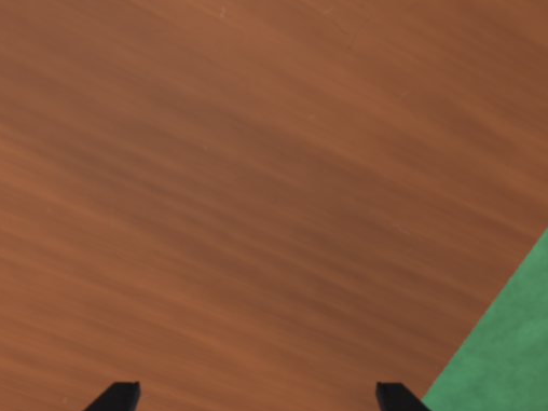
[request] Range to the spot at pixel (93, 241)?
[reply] 19.7 cm
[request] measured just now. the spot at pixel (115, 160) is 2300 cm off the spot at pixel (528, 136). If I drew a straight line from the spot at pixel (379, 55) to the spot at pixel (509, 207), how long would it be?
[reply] 9.1 cm
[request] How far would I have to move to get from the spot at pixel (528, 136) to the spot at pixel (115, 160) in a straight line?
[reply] 2300 cm can't be right. It looks like about 17.4 cm.
